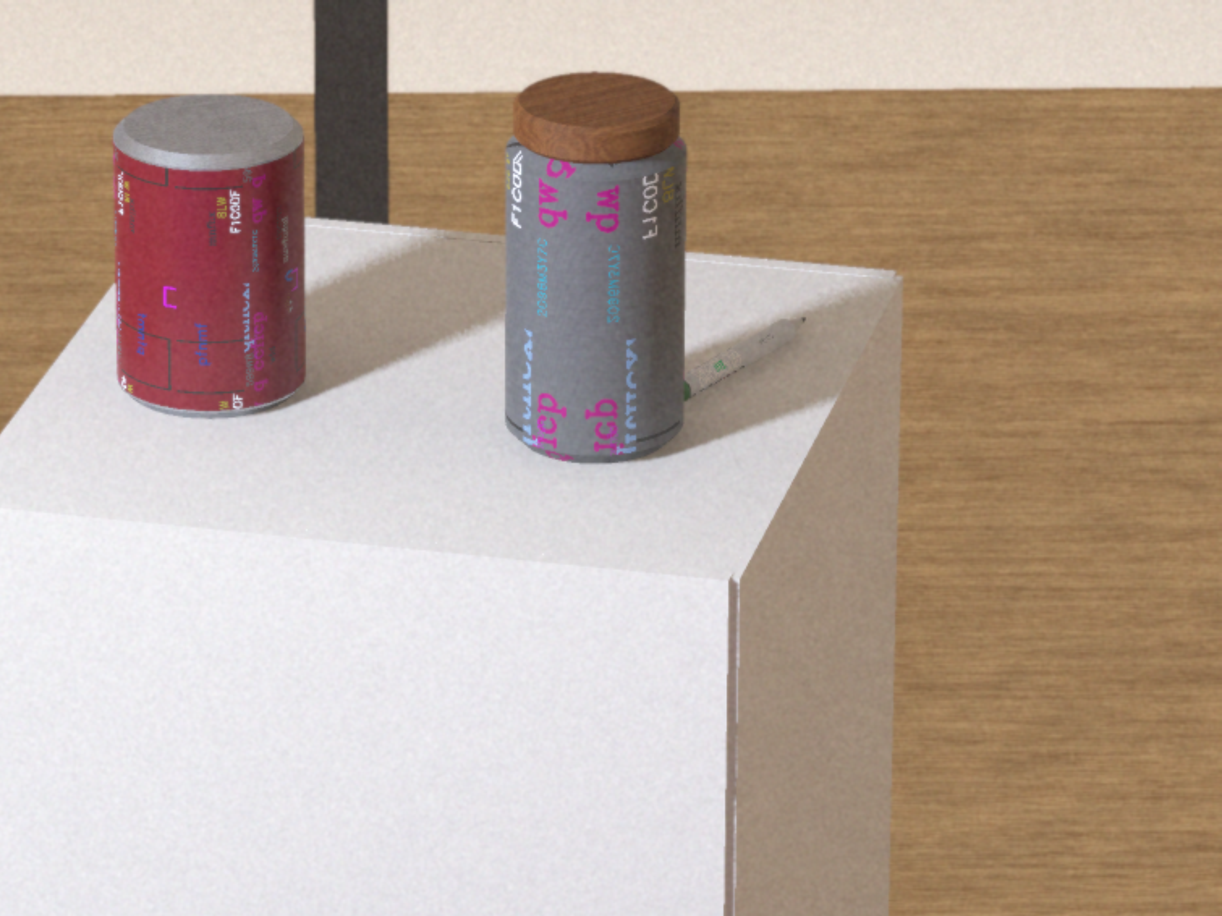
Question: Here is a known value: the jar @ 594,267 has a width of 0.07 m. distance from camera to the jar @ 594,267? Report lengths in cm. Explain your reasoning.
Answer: Physical span ~ 7.0 cm, as given
Opposite edges: (505, 267), (685, 267)
Span in pixels = 685 - 505 = 180 px
Focal length ~ 8850 px
Distance from the camera = focal length * physical span / span in pixels = 8850 * 7.0 / 180 = 344.2 cm
